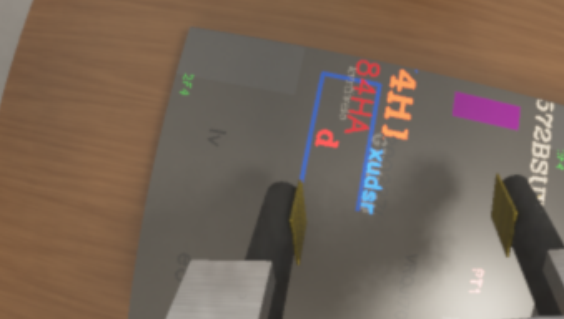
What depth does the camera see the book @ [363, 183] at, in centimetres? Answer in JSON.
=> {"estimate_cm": 19.5}
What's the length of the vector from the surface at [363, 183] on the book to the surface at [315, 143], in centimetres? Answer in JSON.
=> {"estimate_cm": 2.6}
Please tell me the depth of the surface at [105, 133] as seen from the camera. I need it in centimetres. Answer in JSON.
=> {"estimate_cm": 21.6}
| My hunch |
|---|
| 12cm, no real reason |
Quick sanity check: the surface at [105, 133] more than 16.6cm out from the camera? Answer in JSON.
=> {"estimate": true}
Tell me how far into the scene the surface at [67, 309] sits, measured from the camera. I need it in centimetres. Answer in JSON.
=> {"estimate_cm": 20.6}
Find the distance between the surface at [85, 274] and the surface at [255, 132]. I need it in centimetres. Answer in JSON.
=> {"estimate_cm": 10.5}
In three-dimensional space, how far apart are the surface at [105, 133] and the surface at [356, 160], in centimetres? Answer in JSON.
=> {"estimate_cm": 11.8}
